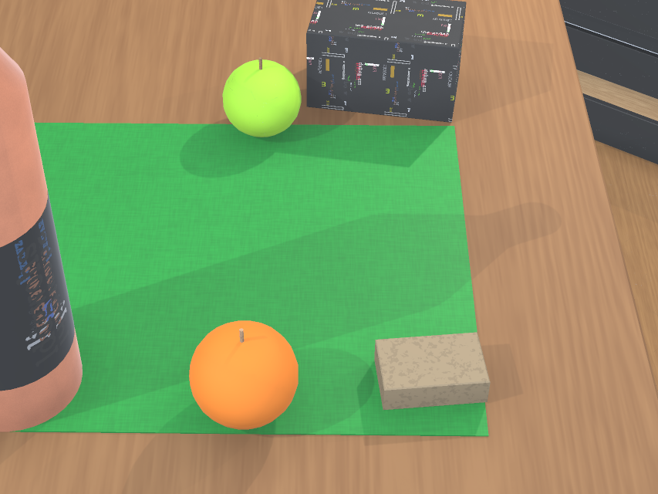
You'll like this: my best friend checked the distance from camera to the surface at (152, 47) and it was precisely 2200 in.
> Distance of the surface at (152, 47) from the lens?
About 42.8 in, going by the photo. Is 2200 in a typo?
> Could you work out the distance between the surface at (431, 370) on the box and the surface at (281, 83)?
around 11.2 in
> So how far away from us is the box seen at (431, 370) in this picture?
around 31.3 in
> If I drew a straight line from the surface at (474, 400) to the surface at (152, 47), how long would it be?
around 18.4 in
